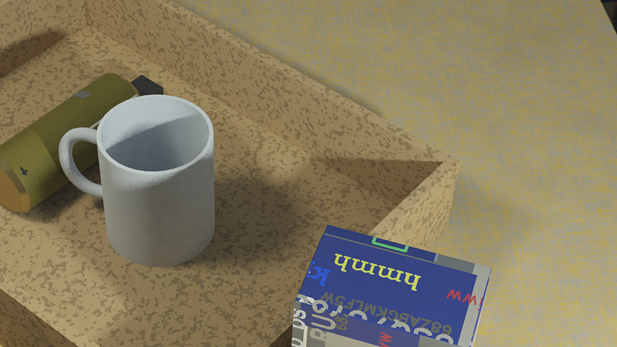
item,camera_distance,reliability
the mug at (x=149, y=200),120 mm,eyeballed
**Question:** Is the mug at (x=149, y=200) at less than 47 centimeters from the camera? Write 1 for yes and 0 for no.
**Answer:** 0

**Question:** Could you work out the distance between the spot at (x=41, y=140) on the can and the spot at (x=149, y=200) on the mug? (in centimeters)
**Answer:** 12 centimeters

